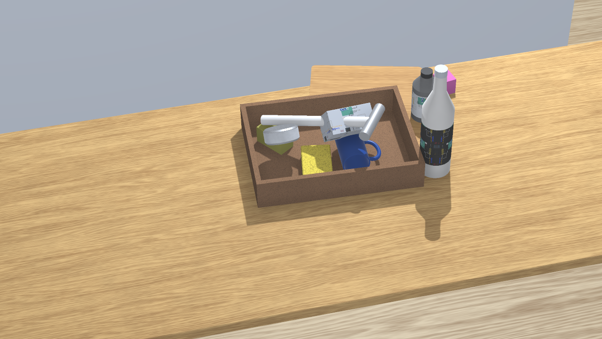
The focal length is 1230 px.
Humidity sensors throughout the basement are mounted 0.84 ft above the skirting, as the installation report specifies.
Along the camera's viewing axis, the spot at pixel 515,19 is 12 ft out.
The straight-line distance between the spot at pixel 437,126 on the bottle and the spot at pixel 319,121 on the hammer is 1 ft.
